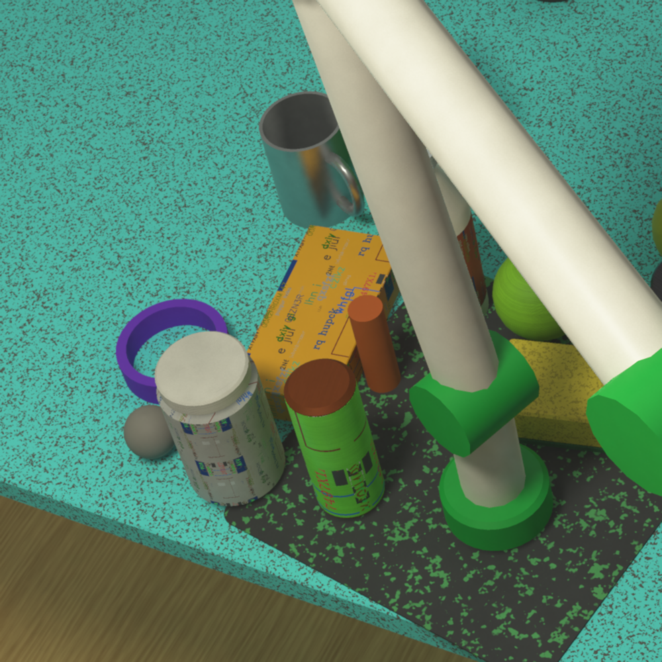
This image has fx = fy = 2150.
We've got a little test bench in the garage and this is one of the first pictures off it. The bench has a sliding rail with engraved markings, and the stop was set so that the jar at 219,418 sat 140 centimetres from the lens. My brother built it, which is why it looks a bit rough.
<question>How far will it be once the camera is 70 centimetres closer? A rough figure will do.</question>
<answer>70 centimetres</answer>
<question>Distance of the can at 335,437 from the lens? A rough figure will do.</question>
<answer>138 centimetres</answer>
